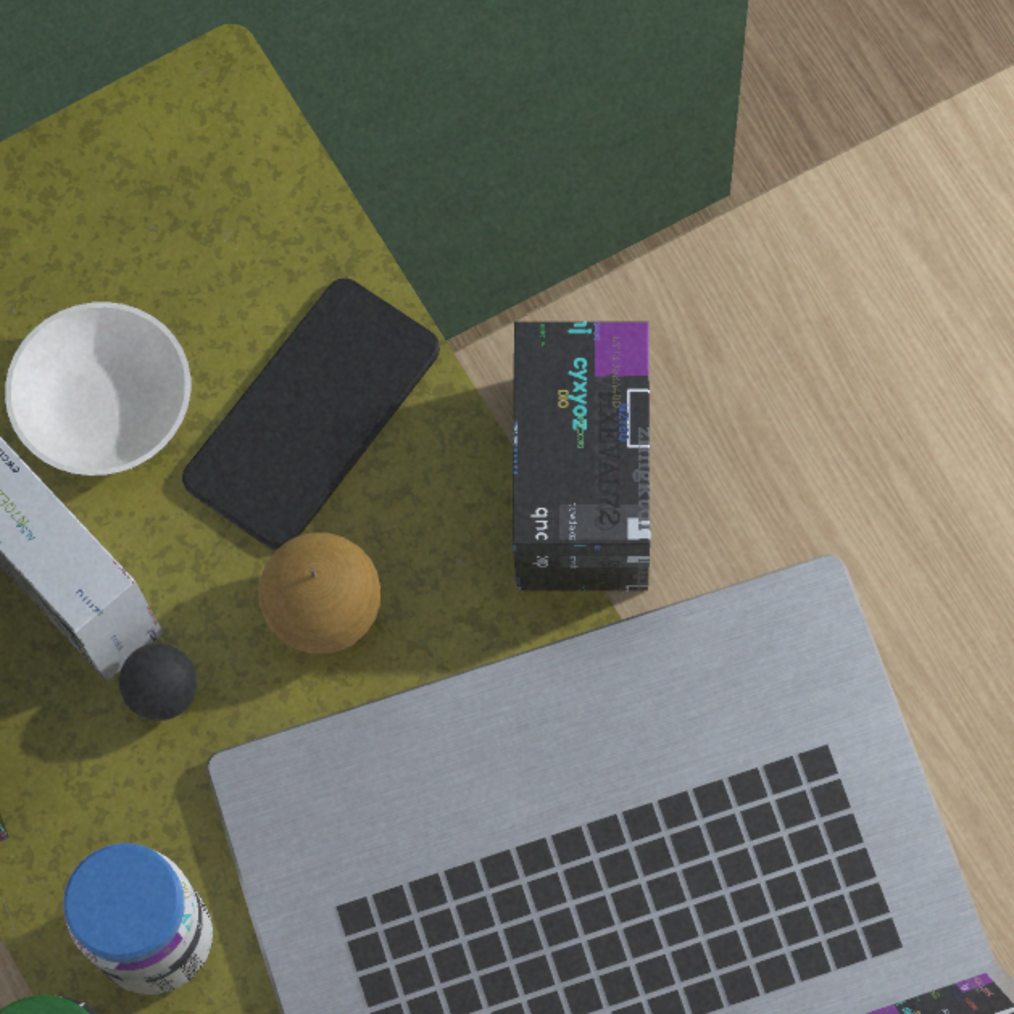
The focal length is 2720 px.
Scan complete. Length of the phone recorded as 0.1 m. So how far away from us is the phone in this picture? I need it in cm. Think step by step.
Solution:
Actual size = 10.0 cm (given)
Endpoints: (228, 519), (393, 306)
Size in pixels = √((393 - 228)² + (519 - 306)²) = 269 px
Depth = focal length · actual size / size in pixels = 2720 · 10.0 / 269 = 101.1 cm
